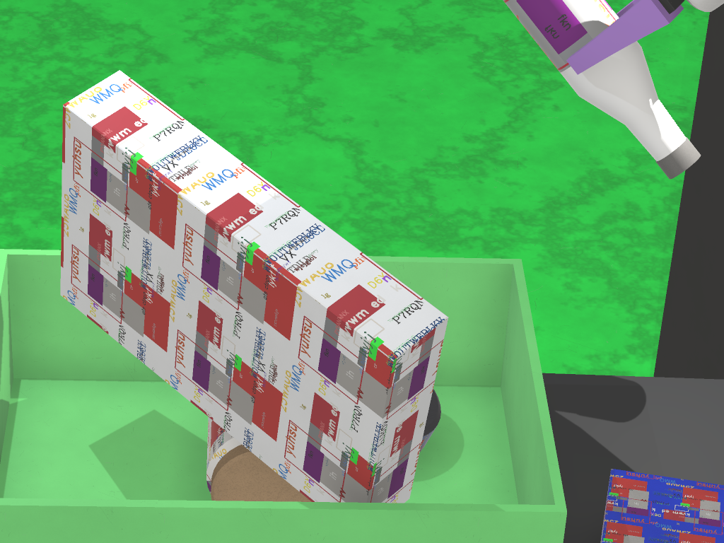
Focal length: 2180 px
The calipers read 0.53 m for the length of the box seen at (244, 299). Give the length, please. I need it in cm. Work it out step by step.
Actual span ≈ 53.0 cm, as given
No estimate is needed, so the answer is 53.0 cm.
